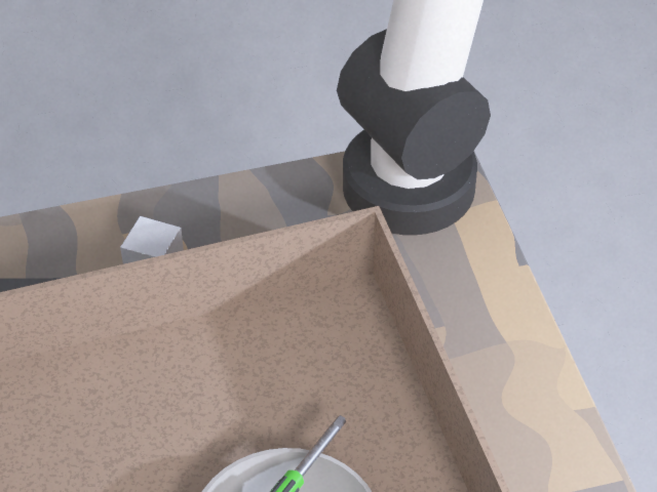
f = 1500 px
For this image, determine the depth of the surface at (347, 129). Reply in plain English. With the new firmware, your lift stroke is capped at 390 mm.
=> Somewhere near 2402 mm.
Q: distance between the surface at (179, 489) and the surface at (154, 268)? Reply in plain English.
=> Just about 166 mm.
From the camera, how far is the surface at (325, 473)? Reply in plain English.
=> I'd say 1044 mm.
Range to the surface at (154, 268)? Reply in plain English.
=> 1113 mm.
